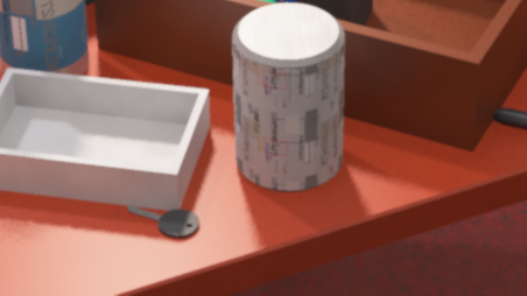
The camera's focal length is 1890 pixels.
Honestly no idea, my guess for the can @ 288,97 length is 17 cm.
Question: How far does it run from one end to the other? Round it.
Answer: 13 cm

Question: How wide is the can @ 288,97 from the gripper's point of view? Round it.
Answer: 7 cm

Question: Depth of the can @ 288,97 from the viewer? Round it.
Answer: 123 cm

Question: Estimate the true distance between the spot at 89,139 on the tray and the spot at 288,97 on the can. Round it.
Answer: 17 cm

